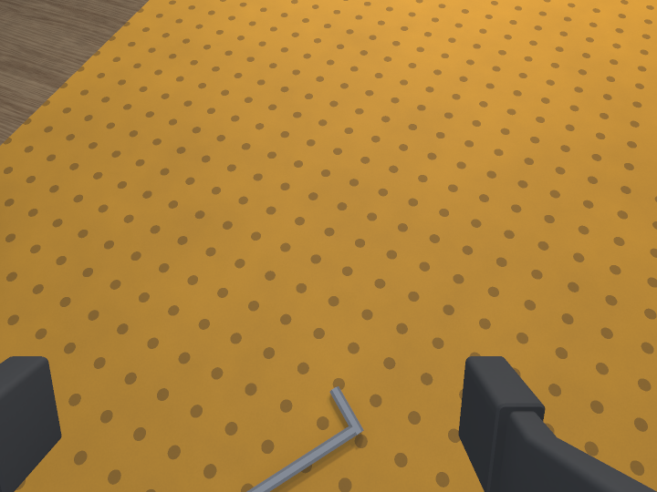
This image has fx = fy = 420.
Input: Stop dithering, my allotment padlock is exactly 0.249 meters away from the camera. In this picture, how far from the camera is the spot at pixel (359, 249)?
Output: 0.253 meters.
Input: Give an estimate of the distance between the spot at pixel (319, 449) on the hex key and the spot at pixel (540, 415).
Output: 0.134 meters.
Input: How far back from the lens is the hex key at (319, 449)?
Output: 0.198 meters.
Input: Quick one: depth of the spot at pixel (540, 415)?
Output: 0.089 meters.
